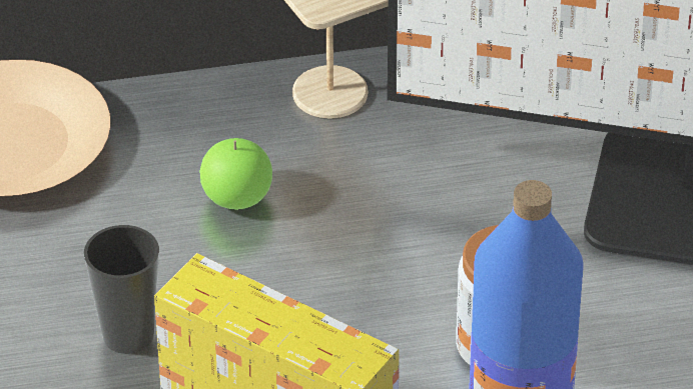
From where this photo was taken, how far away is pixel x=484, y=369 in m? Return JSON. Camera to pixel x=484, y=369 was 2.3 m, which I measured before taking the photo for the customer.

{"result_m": 2.3}

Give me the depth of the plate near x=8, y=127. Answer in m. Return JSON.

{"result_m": 2.7}

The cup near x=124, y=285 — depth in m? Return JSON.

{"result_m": 2.43}

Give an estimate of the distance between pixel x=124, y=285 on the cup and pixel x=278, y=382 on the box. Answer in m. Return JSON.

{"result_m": 0.19}

